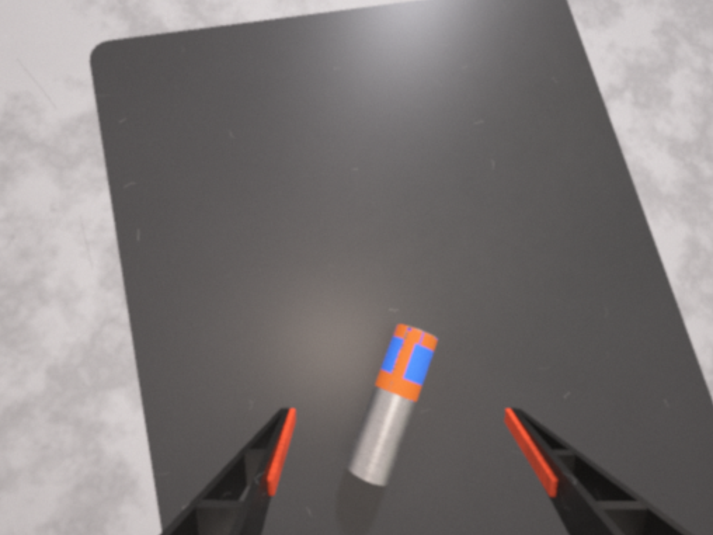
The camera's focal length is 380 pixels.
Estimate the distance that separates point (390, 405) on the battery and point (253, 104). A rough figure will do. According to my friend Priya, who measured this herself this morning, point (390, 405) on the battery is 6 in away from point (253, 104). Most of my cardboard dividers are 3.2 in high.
6 in
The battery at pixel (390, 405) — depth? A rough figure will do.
~6 in
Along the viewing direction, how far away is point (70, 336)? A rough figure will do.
~6 in
